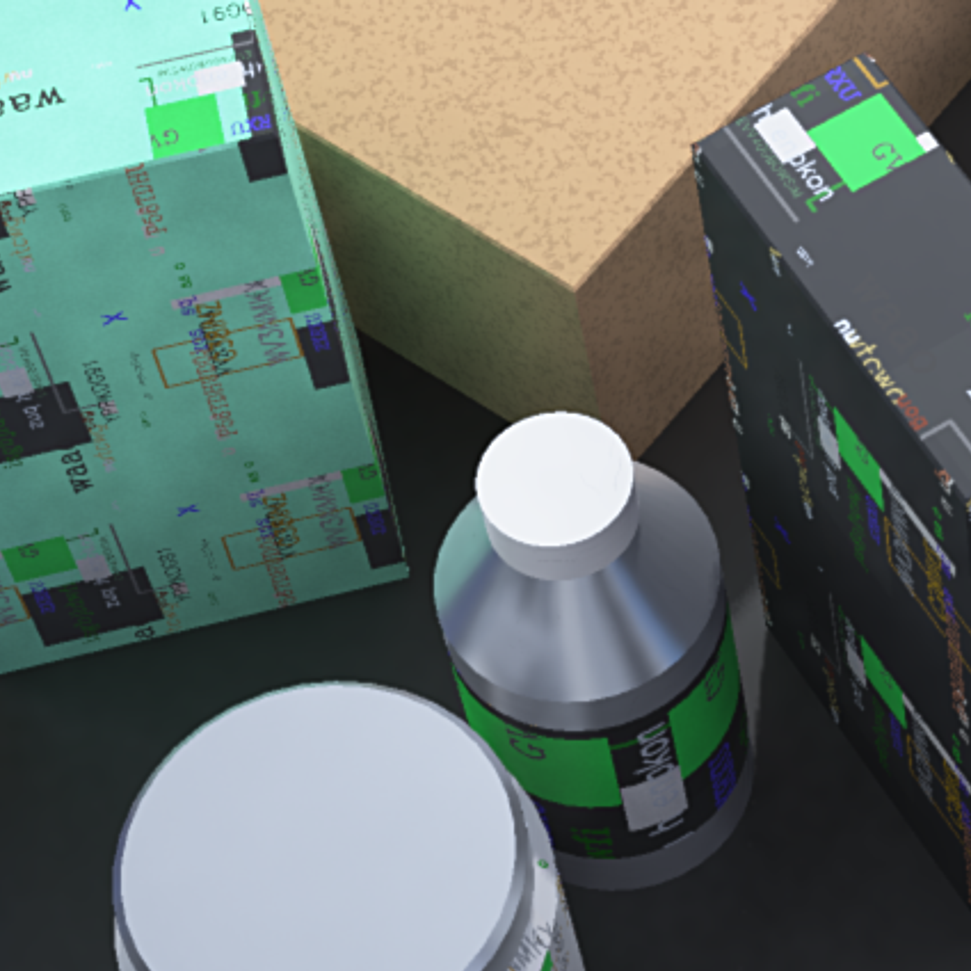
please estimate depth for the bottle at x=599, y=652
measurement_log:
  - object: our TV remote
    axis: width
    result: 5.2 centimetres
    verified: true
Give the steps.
Actual size ≈ 5.6 cm
Opposite edges: (455, 678), (730, 623)
Apparent size = √((730 - 455)² + (678 - 623)²) = 280 px
Focal length ≈ 4160 px
Depth = focal length · actual size / apparent size = 4160 · 5.6 / 280 = 83.2 cm
